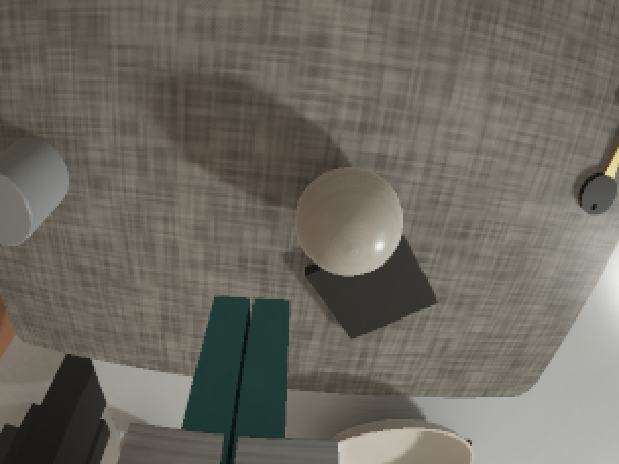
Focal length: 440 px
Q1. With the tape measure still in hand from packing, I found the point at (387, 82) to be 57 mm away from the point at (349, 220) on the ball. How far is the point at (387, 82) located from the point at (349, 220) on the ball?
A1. 57 mm

